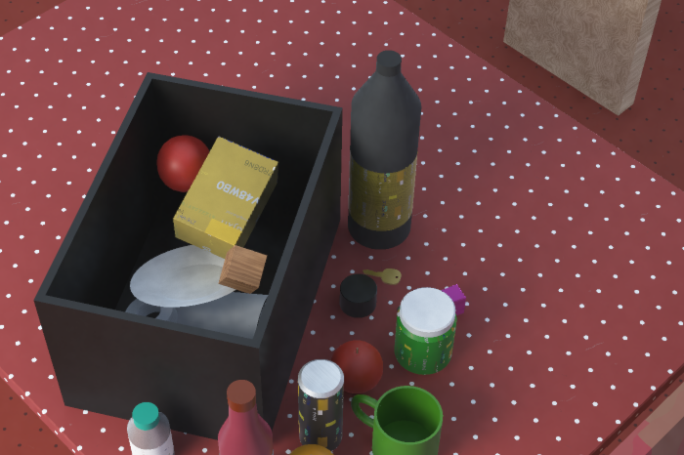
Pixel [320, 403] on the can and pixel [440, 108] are 2.1 feet apart.
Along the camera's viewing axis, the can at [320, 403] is 4.7 feet out.
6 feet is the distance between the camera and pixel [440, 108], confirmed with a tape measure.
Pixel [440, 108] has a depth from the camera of 6 feet.
